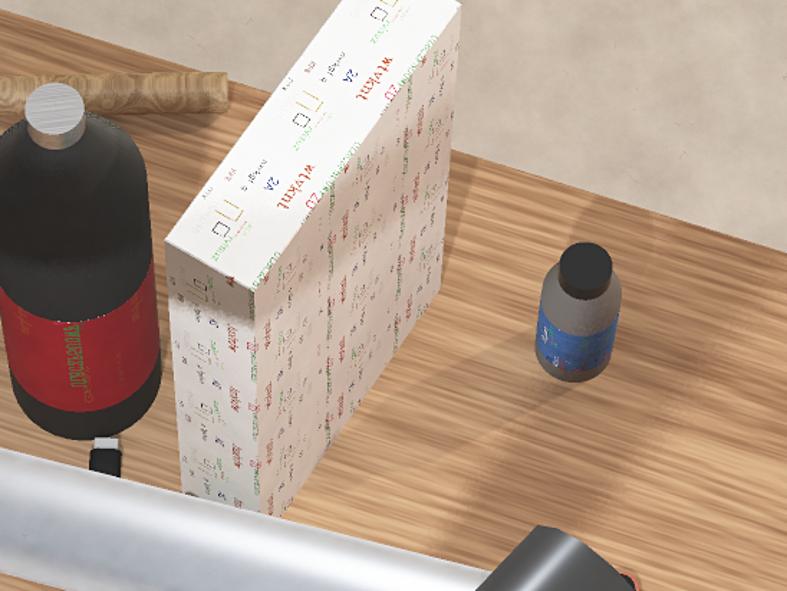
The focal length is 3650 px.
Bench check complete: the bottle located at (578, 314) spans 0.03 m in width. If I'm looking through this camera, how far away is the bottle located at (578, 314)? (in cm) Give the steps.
Real size ≈ 3.0 cm (from the question)
Opposite edges: (540, 306), (616, 317)
Apparent size = √((616 - 540)² + (317 - 306)²) = 77 px
Distance = focal length × real size / apparent size = 3650 × 3.0 / 77 = 142.2 cm
